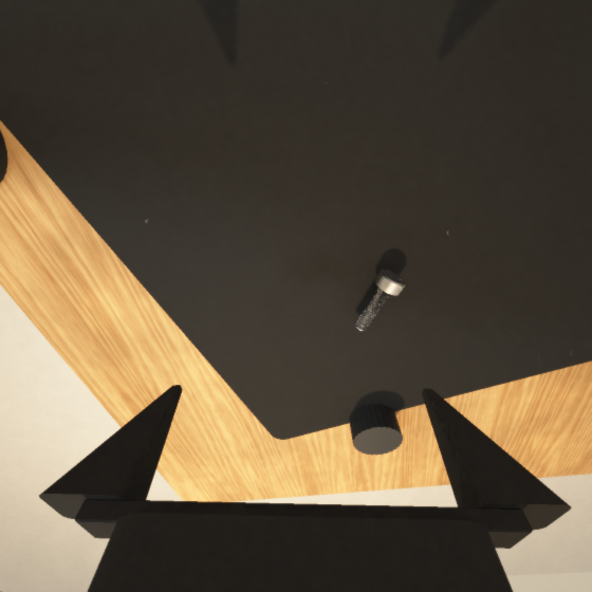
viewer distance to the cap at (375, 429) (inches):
13
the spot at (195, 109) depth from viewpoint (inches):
7.5
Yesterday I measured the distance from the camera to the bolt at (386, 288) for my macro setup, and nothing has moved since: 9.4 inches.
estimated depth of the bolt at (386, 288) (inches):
9.4
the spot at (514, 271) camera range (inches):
10
